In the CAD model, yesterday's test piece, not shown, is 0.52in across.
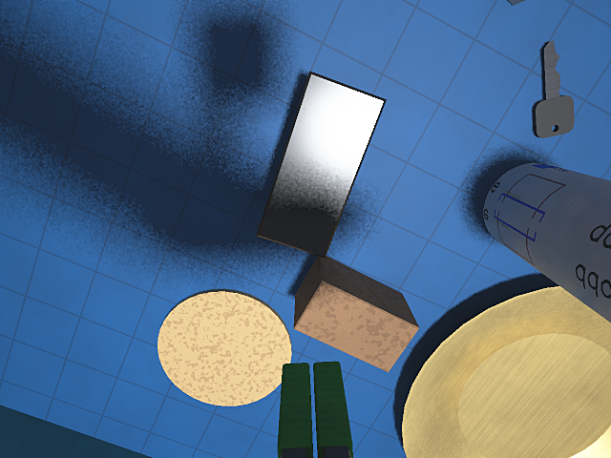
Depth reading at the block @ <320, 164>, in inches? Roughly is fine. 8in
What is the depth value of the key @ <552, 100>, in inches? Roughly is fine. 9in
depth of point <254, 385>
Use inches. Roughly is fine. 11in
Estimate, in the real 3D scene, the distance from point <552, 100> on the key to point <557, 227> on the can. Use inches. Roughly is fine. 4in
